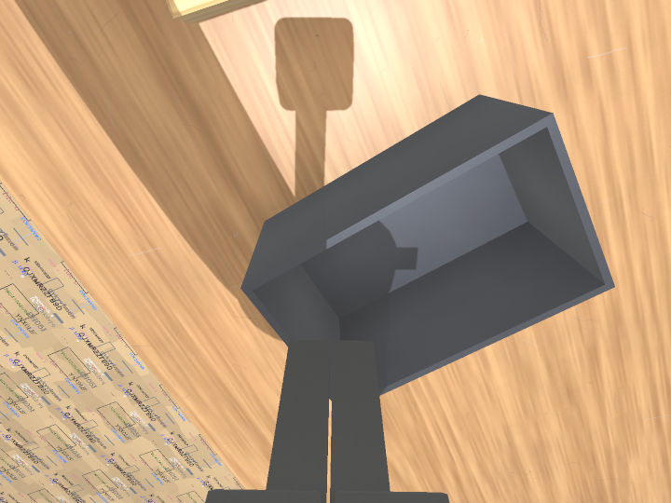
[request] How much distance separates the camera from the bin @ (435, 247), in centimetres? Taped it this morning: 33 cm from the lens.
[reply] 33 cm
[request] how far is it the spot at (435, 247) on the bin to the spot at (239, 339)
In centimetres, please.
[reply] about 18.5 cm
